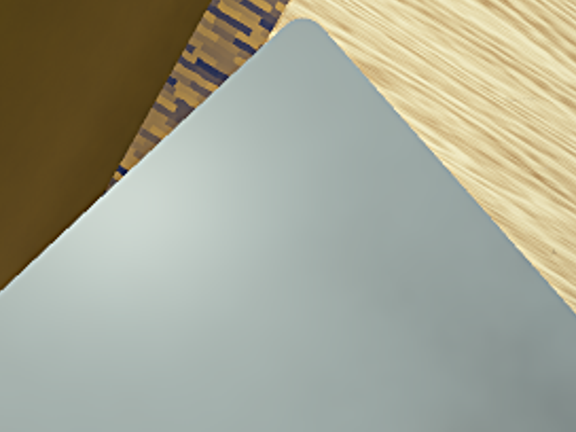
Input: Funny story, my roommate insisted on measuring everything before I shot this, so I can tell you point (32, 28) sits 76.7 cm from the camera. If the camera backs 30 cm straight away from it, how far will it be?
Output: 106.7 cm
